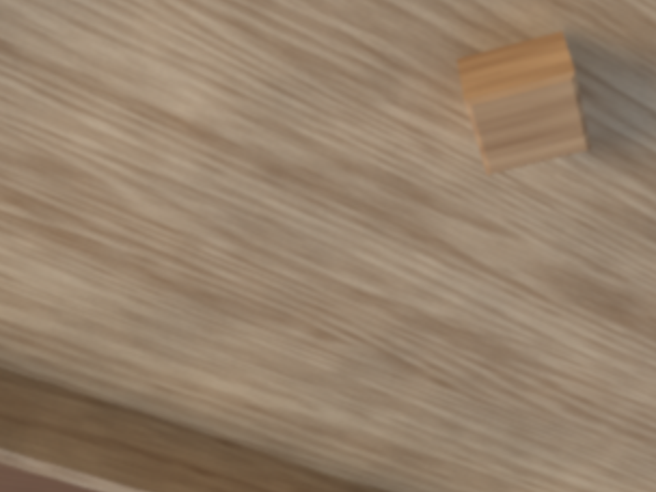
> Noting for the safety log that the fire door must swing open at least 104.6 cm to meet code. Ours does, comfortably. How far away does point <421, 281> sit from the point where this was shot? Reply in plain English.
Along the camera's viewing axis, point <421, 281> is 24.5 cm out.
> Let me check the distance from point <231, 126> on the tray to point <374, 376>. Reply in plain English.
The straight-line distance between point <231, 126> on the tray and point <374, 376> is 8.5 cm.
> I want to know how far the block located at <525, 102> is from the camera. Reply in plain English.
Seen from the camera, the block located at <525, 102> lies at a depth of 19 cm.
